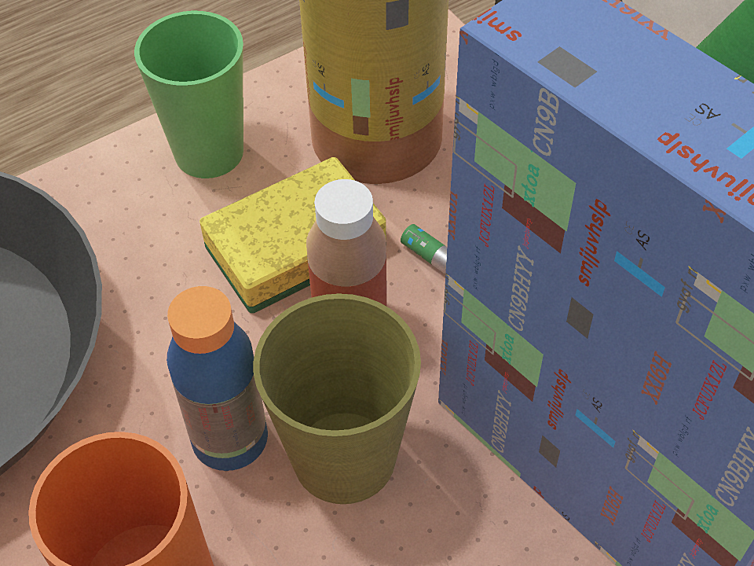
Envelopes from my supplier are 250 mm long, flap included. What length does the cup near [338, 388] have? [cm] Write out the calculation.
Distance from the camera ≈ 58.6 cm
Edges: (307, 299), (388, 479)
Apparent size = √((388 - 307)² + (479 - 299)²) = 197 px
Focal length ≈ 1150 px
Physical size = distance from the camera · apparent size / focal length = 58.6 · 197 / 1150 = 10.0 cm
